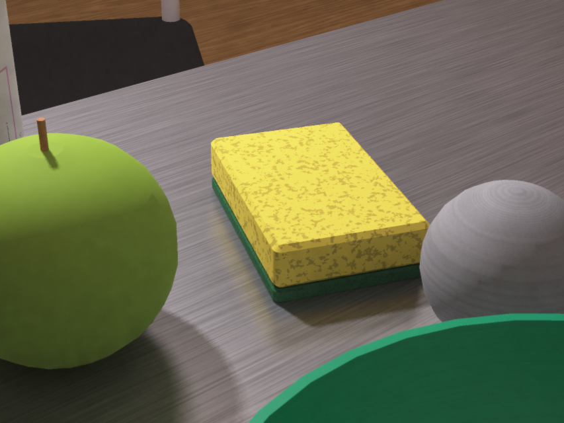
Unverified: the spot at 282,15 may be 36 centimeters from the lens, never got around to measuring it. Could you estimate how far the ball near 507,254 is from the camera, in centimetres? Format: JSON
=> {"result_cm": 29.3}
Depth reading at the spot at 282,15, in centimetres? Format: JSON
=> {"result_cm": 293}
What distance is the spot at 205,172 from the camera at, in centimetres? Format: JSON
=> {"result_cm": 43.6}
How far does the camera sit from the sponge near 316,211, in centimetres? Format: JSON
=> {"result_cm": 35.8}
